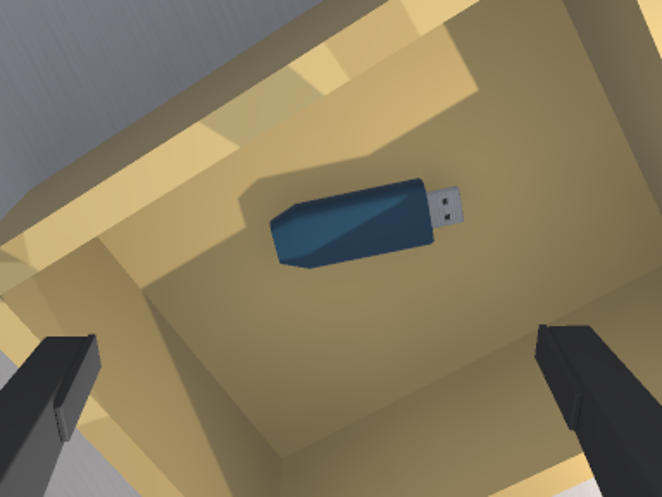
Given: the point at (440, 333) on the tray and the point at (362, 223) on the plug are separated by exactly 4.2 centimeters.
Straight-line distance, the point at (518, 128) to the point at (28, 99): 11.3 centimeters.
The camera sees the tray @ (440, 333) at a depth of 19.3 centimeters.
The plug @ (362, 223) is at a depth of 17 centimeters.
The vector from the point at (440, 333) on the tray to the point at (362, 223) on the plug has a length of 4.2 centimeters.
